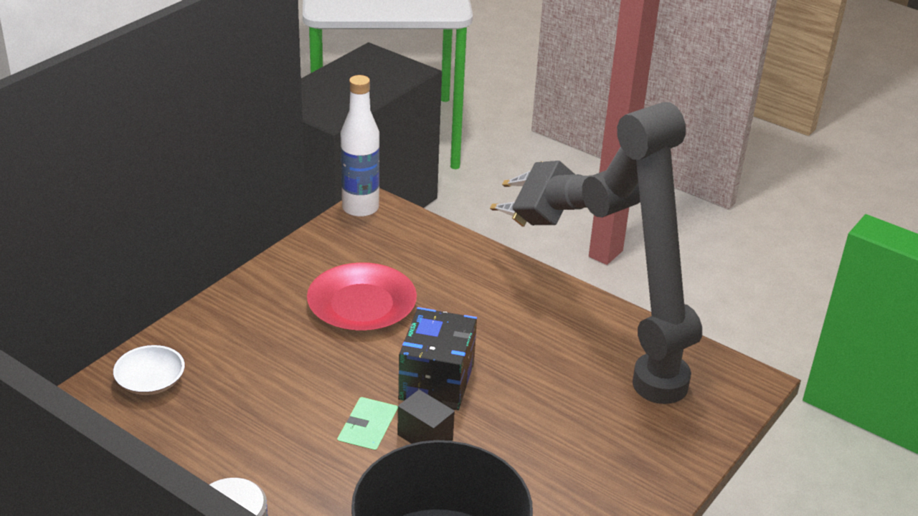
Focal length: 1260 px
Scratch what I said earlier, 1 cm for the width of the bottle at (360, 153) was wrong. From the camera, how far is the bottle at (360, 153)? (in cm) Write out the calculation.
Physical span ≈ 5.9 cm
Opposite edges: (341, 145), (379, 145)
Span in the image = 379 - 341 = 38 px
Depth = focal length · physical span / span in the image = 1260 · 5.9 / 38 = 195.6 cm
